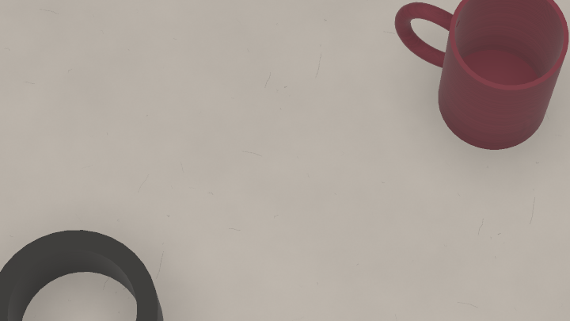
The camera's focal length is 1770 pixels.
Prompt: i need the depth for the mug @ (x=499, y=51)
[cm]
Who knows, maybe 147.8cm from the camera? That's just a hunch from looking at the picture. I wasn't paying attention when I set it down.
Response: 114.4cm

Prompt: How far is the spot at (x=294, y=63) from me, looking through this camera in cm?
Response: 114.8cm

